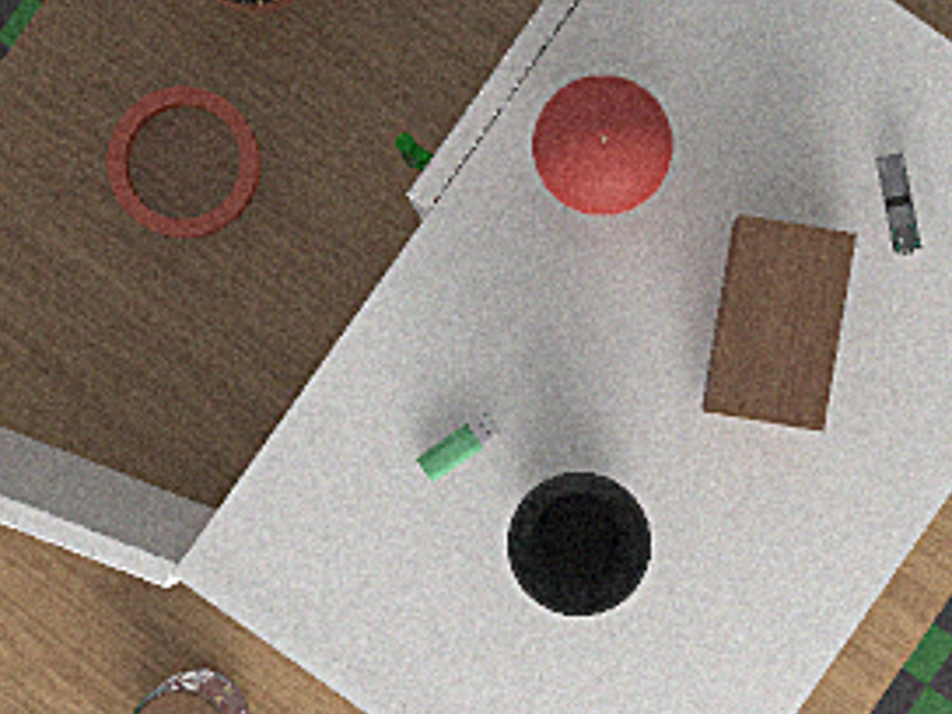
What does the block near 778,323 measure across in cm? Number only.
6

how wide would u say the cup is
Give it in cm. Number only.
7

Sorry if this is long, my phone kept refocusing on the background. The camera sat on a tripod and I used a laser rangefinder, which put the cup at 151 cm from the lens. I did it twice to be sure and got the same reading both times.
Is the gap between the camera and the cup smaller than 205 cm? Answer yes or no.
Yes

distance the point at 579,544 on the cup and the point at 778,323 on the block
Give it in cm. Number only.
16

